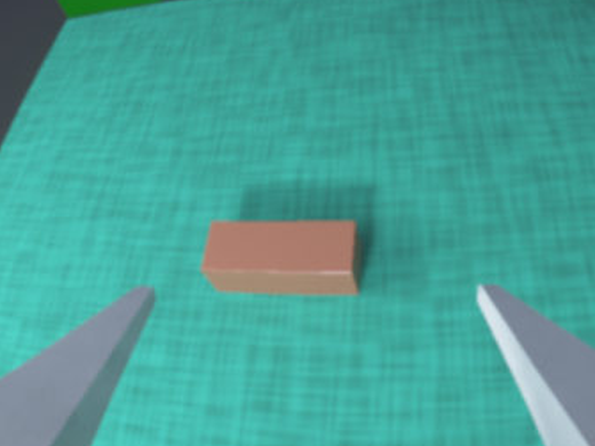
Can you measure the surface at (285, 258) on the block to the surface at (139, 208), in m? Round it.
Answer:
Approx. 0.16m
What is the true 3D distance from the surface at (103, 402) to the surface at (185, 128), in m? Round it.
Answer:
Approx. 0.41m
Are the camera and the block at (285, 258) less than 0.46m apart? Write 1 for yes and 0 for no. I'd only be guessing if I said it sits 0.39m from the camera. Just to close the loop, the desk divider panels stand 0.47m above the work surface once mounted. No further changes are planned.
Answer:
1
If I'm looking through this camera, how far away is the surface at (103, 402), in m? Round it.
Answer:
Approx. 0.11m
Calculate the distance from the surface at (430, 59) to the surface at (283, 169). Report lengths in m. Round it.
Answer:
Approx. 0.17m
